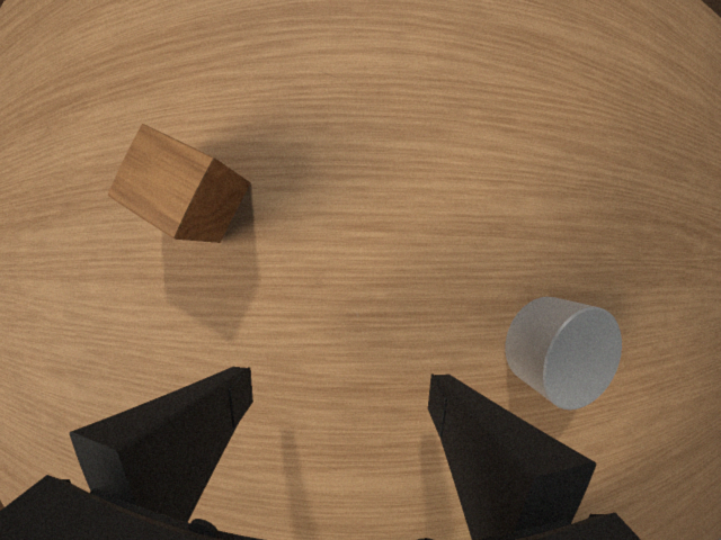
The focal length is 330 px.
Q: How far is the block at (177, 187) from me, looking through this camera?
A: 0.113 metres
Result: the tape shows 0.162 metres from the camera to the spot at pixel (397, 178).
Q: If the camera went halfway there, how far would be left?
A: 0.081 metres
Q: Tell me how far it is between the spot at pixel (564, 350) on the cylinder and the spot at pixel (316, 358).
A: 0.122 metres
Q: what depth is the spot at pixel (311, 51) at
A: 0.158 metres
